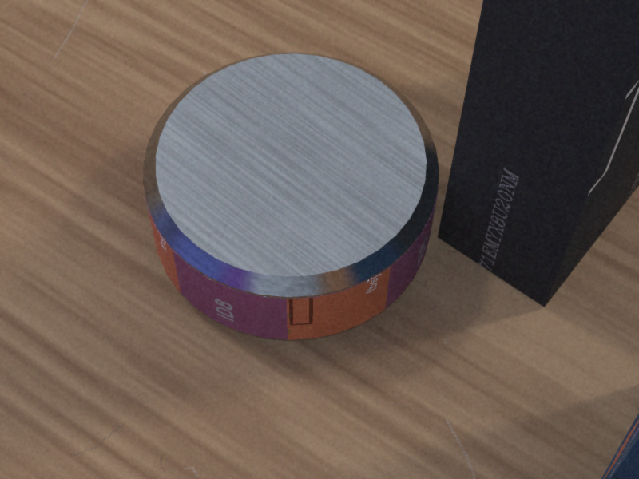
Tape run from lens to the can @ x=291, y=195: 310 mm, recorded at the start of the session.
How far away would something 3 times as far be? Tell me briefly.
That would be 930 mm.
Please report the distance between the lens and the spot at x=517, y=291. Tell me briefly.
The camera is 334 mm from the spot at x=517, y=291.
